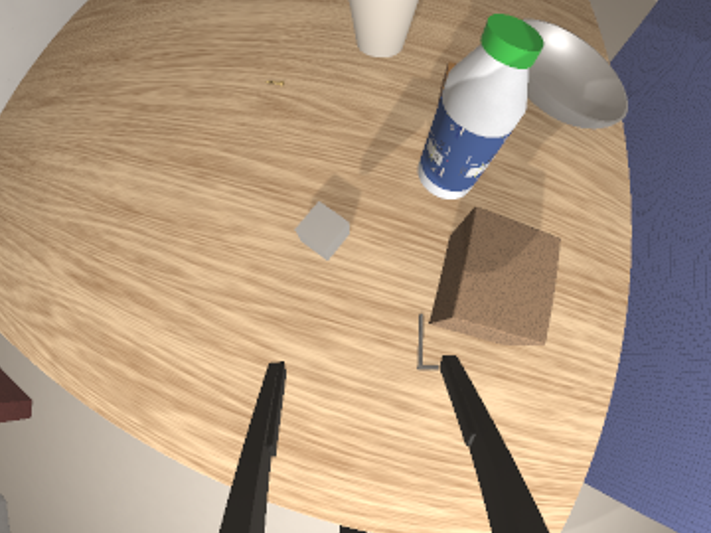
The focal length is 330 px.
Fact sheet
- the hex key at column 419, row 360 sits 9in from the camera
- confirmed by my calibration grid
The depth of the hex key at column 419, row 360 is 9in.
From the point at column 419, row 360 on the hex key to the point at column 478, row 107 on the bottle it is 7in.
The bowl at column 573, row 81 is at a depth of 11in.
